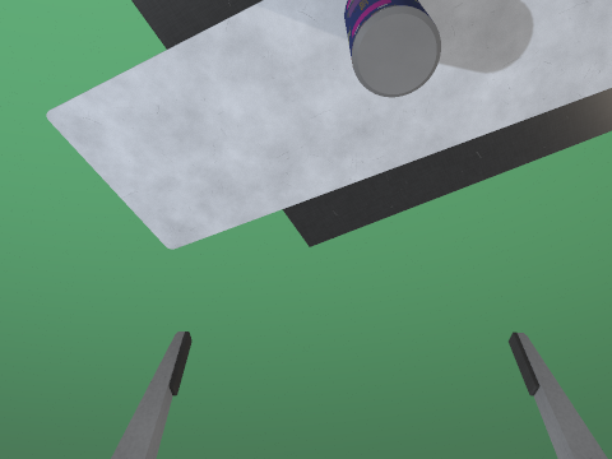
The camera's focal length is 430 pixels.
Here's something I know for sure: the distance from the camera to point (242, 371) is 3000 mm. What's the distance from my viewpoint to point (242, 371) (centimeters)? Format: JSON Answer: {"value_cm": 300}
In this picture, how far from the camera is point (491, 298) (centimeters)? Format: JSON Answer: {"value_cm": 246.8}
